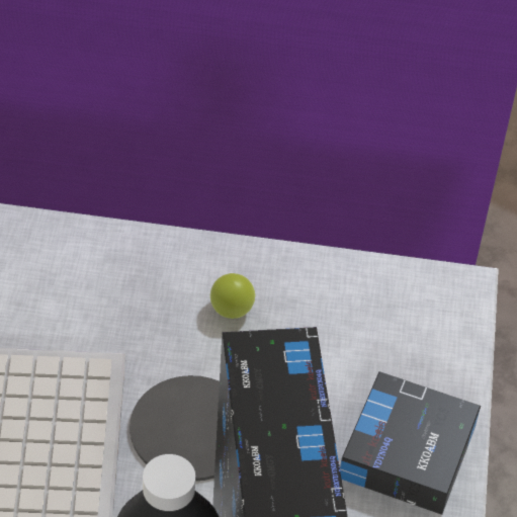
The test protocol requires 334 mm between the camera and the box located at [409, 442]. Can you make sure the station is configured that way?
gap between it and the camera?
approx. 1189 mm

